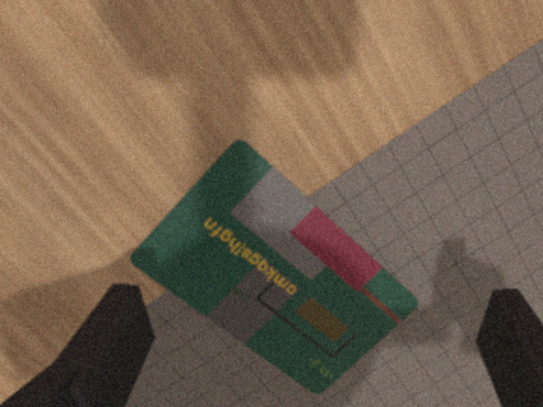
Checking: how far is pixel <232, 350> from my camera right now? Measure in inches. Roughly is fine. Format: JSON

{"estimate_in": 6}

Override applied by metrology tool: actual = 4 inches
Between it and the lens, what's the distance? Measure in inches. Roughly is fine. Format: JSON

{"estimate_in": 4}

